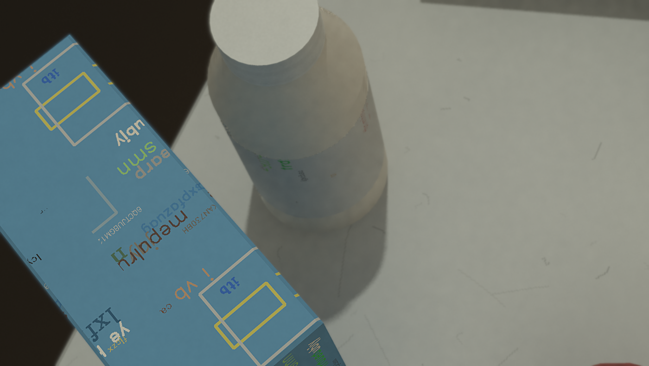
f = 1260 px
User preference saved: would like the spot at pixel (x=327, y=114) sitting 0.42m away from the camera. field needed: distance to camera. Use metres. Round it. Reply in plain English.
It's 0.36m away.
